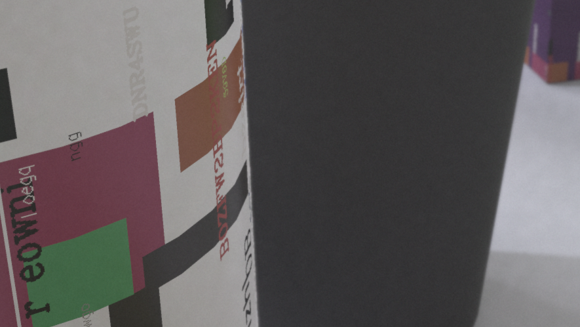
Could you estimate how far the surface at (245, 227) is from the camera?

182 millimeters

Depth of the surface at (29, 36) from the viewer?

136 millimeters

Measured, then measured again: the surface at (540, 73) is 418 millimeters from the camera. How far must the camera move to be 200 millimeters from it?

218 millimeters

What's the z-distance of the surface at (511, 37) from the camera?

248 millimeters

